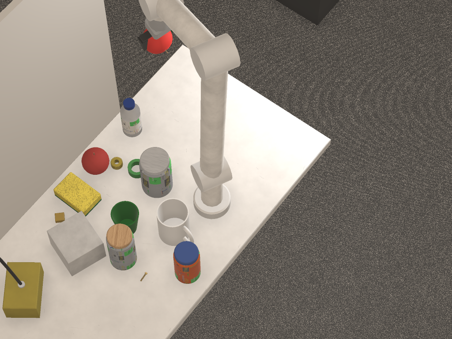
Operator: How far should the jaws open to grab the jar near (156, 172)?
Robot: Somewhere near 8 centimeters.
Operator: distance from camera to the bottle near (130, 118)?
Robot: 309 centimeters.
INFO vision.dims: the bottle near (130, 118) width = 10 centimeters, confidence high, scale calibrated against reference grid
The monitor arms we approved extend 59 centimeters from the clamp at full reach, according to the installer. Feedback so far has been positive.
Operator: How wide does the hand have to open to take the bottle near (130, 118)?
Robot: You said it's 10 centimeters.
